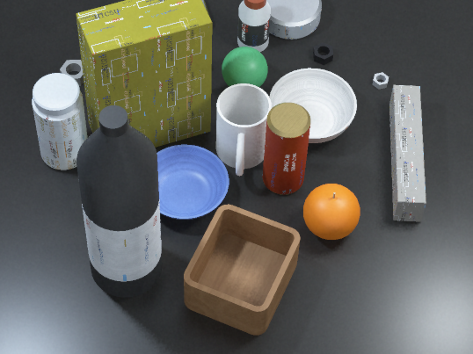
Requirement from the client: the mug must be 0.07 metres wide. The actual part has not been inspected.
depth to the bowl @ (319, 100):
1.75 metres
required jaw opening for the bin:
0.12 metres
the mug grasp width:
0.06 metres
